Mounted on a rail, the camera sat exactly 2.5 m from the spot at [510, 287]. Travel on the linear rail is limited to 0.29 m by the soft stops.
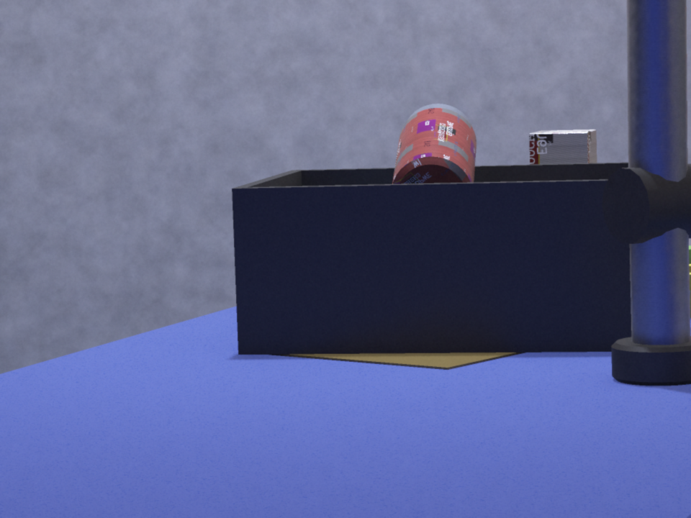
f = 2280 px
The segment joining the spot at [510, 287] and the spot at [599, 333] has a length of 0.11 m.
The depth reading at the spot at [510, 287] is 2.5 m.
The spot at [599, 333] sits 2.49 m from the camera.
